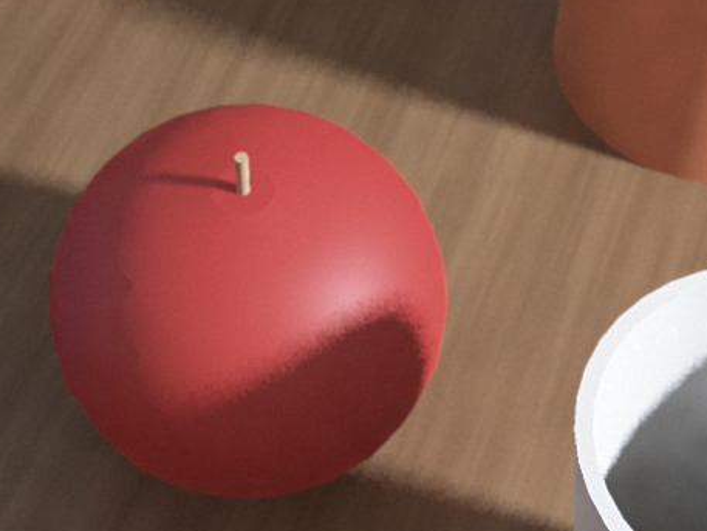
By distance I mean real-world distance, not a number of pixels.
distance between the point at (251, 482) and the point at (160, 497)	43 mm
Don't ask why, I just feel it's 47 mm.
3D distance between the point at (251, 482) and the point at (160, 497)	43 mm
